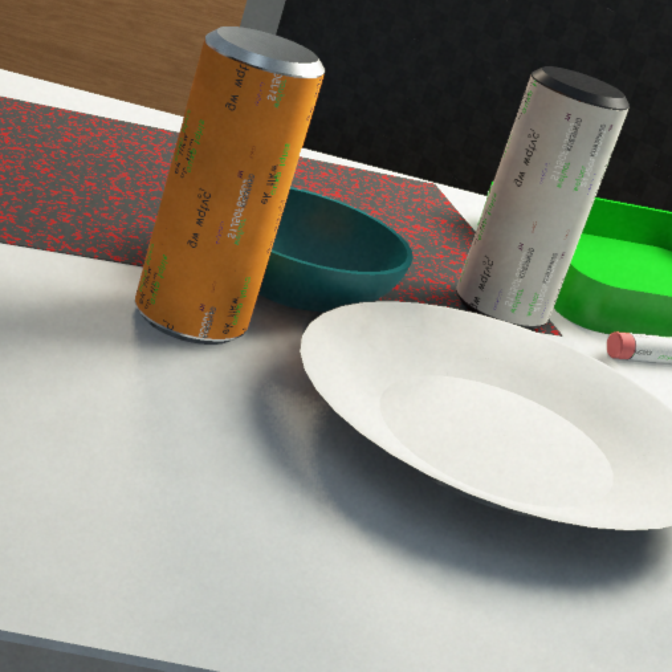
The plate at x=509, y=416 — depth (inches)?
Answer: 26 in
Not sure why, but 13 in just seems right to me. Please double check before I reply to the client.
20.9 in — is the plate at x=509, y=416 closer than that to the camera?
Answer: no
